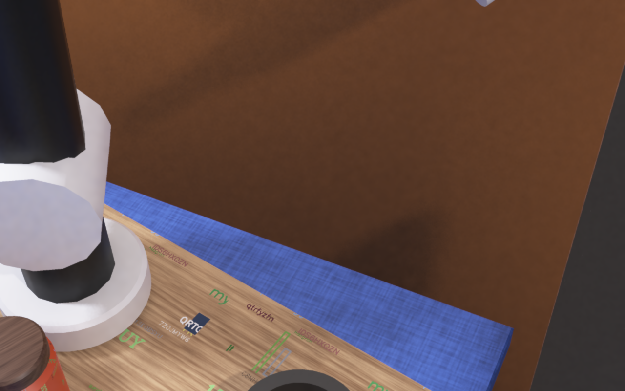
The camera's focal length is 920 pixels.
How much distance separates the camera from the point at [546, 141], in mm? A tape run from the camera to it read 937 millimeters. 937 millimeters
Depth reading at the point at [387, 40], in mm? 941 millimeters
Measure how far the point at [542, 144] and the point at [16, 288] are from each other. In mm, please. 533 millimeters
